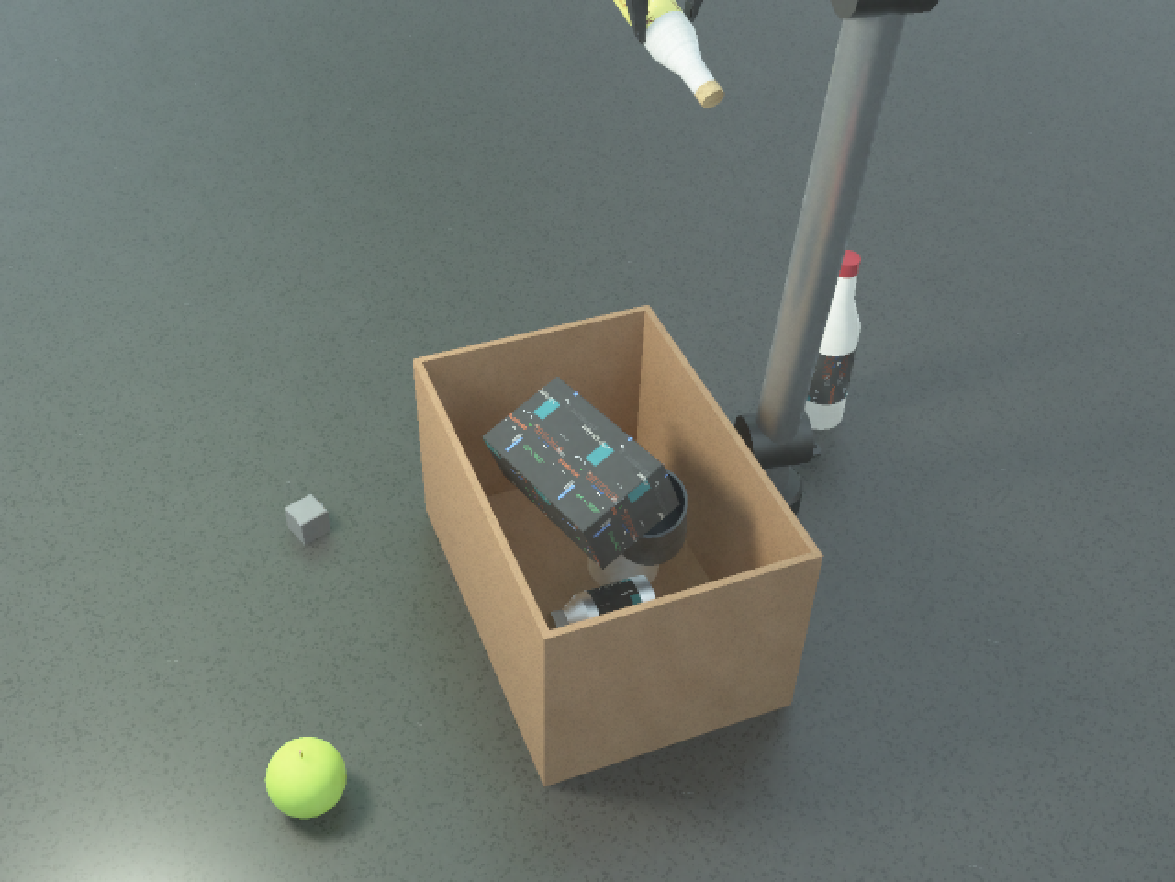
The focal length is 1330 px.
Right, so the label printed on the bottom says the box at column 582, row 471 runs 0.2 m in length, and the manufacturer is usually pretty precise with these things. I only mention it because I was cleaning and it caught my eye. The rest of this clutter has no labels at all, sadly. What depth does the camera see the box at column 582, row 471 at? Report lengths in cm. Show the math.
Actual size = 20.0 cm (as stated)
Edge pixels: (518, 408), (647, 531)
Size in the image = √((647 - 518)² + (531 - 408)²) = 178 px
Distance from the camera = focal length · actual size / size in the image = 1330 · 20.0 / 178 = 149.4 cm
